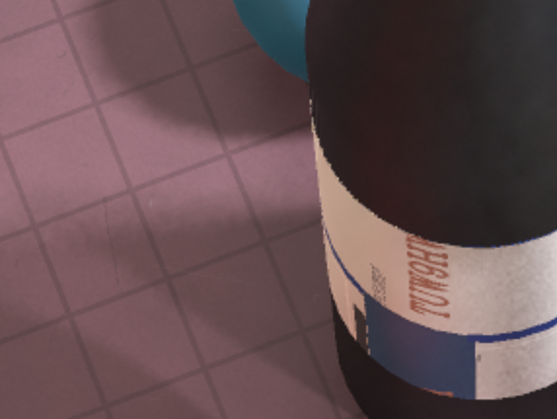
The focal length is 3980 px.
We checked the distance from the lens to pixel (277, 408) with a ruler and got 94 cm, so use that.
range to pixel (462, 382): 88 cm.
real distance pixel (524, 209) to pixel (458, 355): 7.9 cm.
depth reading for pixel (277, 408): 94 cm.
